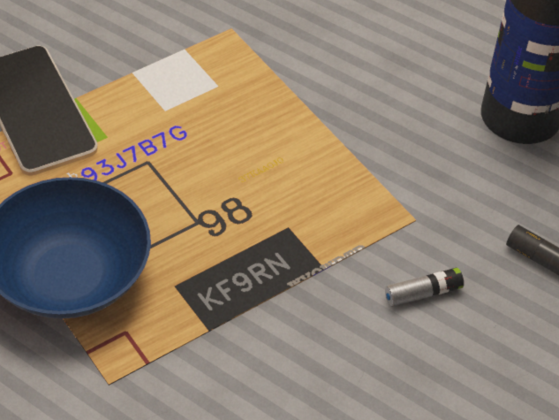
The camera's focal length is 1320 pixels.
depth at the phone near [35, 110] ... 1246 mm
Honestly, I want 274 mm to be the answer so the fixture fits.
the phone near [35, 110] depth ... 1246 mm
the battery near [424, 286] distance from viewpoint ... 1130 mm
